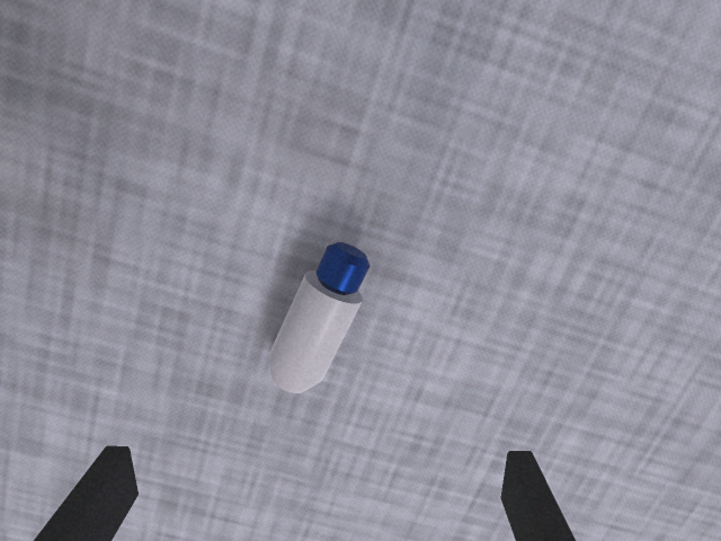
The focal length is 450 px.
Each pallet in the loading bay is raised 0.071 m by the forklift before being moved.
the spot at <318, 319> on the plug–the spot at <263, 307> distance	0.031 m
